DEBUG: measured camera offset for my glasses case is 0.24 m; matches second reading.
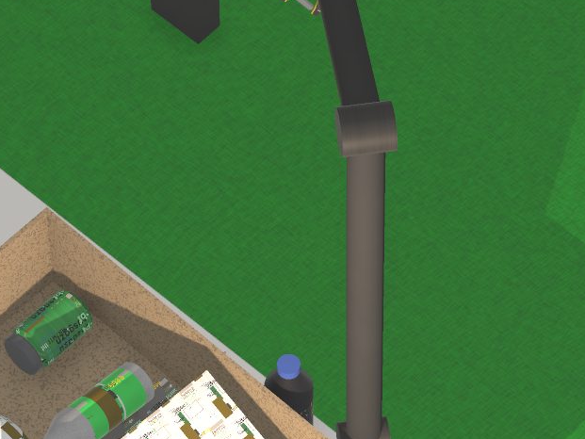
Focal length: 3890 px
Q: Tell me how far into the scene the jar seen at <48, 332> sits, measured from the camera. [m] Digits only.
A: 5.15
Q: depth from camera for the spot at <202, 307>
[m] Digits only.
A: 5.98
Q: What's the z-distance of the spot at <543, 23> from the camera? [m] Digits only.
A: 6.28
